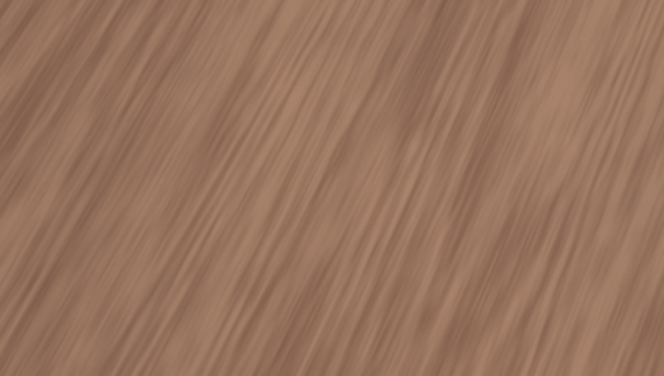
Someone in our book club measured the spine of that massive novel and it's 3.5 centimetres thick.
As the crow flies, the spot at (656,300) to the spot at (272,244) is 15 centimetres.
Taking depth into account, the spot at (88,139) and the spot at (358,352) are 14 centimetres apart.
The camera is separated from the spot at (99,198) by 34 centimetres.
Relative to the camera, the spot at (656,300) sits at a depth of 31 centimetres.
